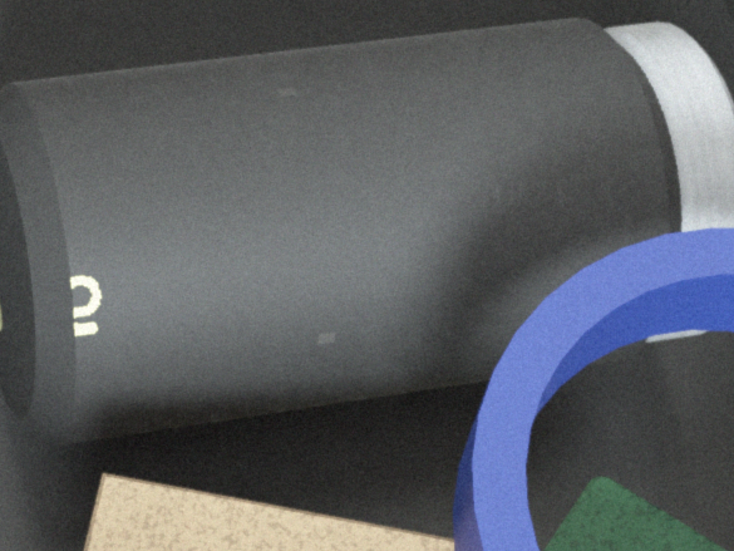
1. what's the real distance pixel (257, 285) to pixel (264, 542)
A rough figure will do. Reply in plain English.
Taking depth into account, pixel (257, 285) and pixel (264, 542) are 5 centimeters apart.
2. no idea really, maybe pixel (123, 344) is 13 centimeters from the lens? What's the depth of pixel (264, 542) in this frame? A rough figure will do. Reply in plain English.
Relative to the camera, pixel (264, 542) sits at a depth of 44 centimeters.
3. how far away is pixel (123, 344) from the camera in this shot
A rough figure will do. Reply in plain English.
The depth of pixel (123, 344) is 47 centimeters.
